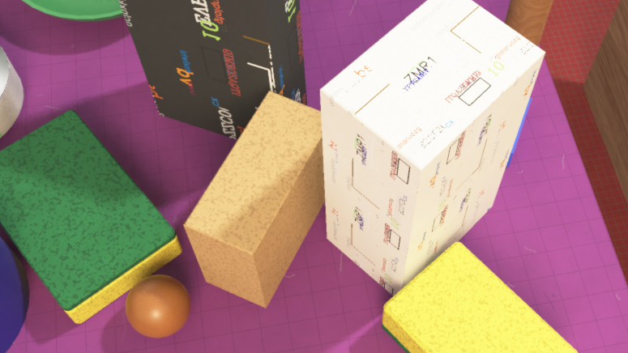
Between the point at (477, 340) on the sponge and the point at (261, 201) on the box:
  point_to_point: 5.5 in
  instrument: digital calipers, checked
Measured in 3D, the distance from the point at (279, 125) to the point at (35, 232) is 6.1 in.
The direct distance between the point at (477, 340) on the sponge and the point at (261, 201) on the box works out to 5.5 in.
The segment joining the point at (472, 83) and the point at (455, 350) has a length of 6 in.
